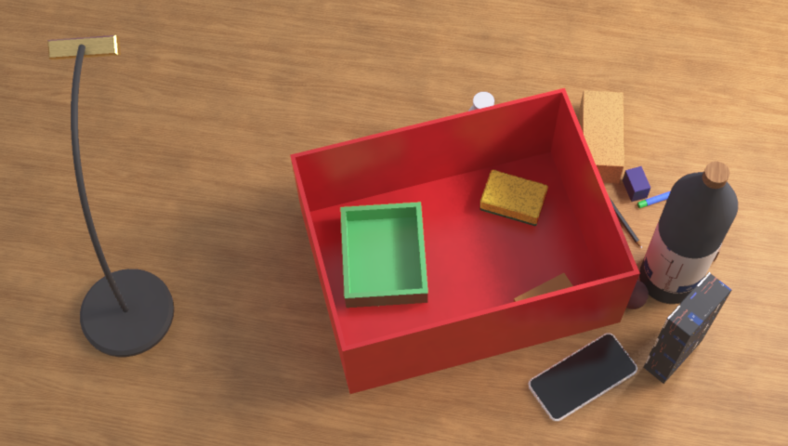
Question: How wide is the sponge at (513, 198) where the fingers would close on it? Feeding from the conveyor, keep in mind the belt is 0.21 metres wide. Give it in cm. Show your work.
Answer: Depth: about 173.2 cm
Endpoints: (485, 189), (542, 206)
Size in the image = sqrt((542 - 485)^2 + (206 - 189)^2) = 59 px
Focal length: about 1170 px
Physical size = depth * size in the image / focal length = 173.2 * 59 / 1170 = 8.7 cm
